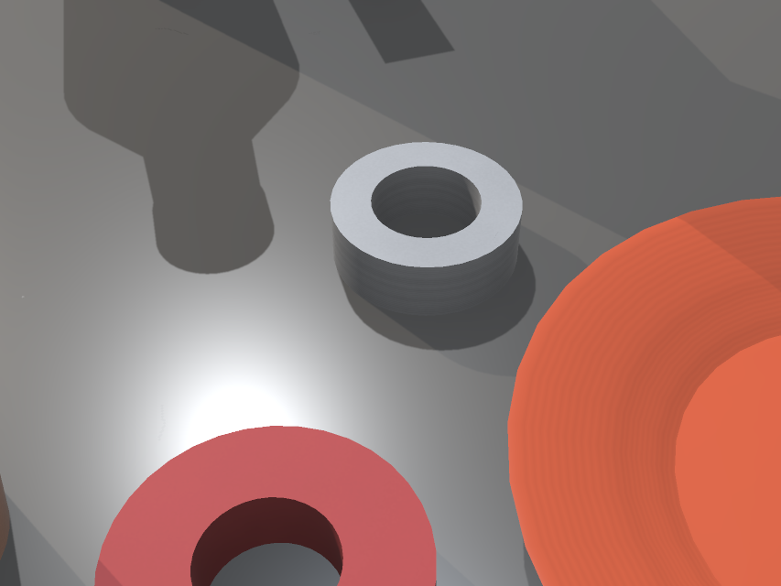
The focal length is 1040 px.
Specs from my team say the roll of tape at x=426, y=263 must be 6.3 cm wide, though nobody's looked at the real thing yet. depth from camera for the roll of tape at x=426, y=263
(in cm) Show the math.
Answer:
True span ≈ 5.3 cm
Edges: (331, 228), (519, 228)
Span in pixels = 519 - 331 = 188 px
Depth = focal length * true span / span in pixels = 1040 * 5.3 / 188 = 29.3 cm
